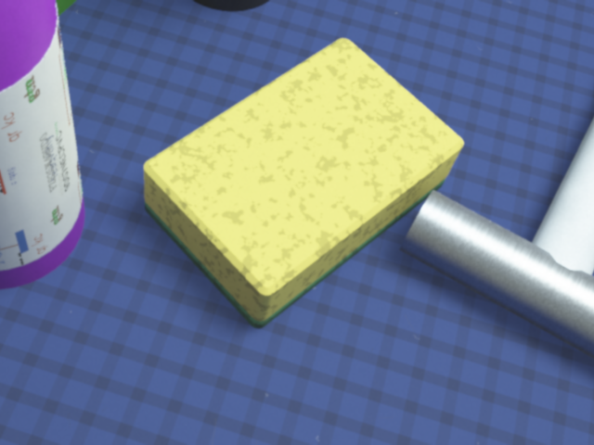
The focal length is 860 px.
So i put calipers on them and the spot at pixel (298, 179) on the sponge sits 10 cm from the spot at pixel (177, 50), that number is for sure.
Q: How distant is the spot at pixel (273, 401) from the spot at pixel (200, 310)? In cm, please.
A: 4.2 cm
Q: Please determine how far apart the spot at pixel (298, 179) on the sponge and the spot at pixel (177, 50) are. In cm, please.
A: 10 cm
